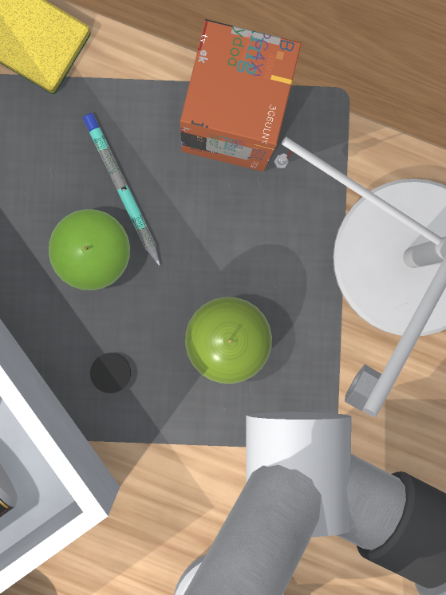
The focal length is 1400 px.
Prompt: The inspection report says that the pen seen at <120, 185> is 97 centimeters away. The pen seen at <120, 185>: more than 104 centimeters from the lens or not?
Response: No

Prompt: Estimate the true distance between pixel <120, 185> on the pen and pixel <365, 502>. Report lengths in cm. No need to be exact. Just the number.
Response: 31

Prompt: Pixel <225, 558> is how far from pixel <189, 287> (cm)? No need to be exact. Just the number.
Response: 30

